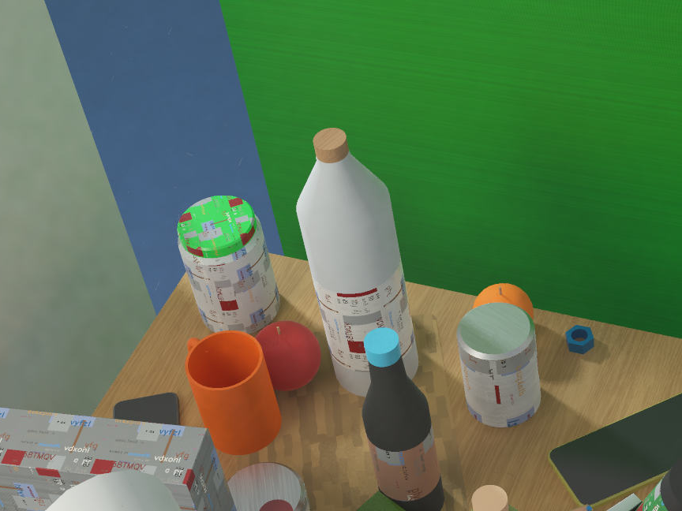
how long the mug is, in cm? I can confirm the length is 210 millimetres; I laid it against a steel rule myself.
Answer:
The overall length of the mug works out to 21 centimetres.
